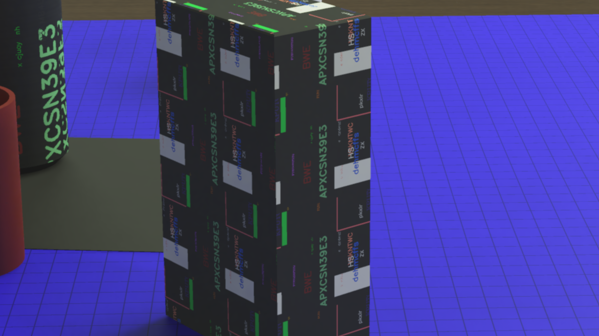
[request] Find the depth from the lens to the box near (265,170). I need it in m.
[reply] about 0.811 m
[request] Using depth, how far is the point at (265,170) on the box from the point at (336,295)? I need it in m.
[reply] about 0.079 m
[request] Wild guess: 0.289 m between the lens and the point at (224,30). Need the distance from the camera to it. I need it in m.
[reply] about 0.814 m
